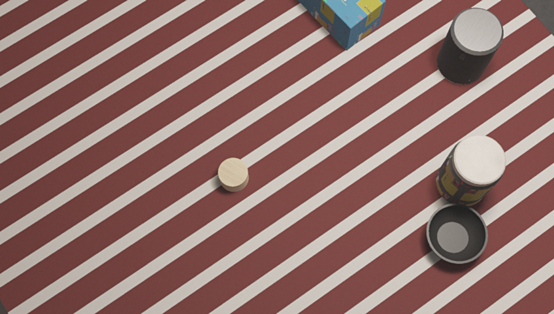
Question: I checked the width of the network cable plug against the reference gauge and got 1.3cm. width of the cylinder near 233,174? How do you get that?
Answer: Depth ≈ 108.6 cm
Opposite edges: (218, 174), (247, 174)
Size in the image = 247 − 218 = 29 px
Focal length ≈ 760 px
True size = depth × size in the image / focal length = 108.6 × 29 / 760 = 4.1 cm
